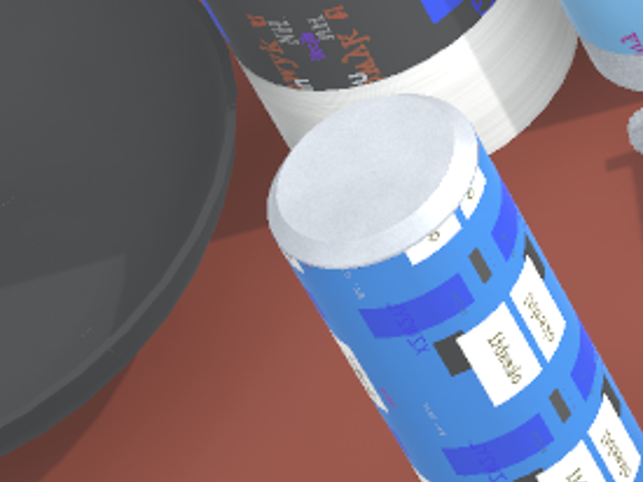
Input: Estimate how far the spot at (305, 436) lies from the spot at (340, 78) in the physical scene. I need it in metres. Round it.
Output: The distance is about 0.1 metres.
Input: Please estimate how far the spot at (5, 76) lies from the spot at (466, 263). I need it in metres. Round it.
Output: I get 0.3 metres.
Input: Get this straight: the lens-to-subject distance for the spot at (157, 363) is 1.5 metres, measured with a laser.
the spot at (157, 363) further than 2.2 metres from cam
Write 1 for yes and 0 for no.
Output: 0
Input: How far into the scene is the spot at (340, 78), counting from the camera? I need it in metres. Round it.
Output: 1.5 metres from the camera.
